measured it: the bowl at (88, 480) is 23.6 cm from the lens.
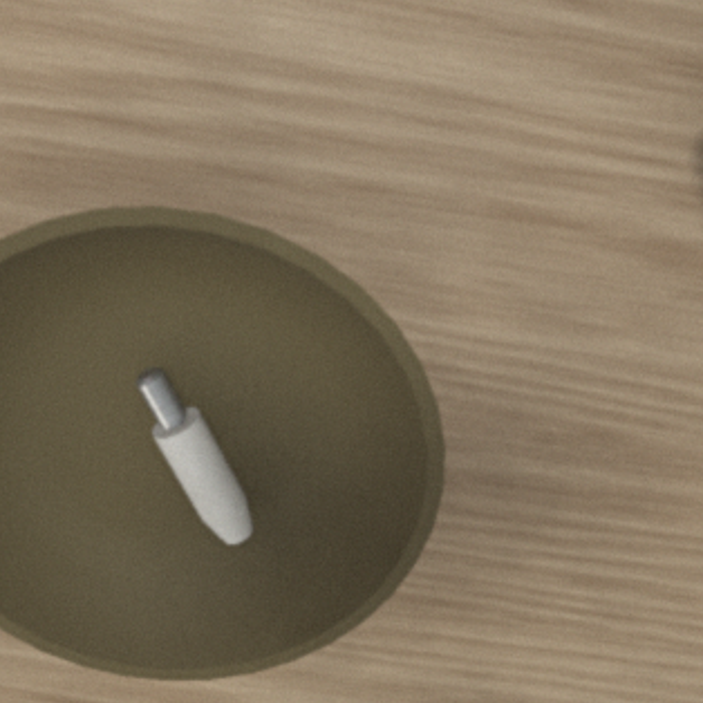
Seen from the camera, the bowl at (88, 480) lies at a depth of 23.6 cm.
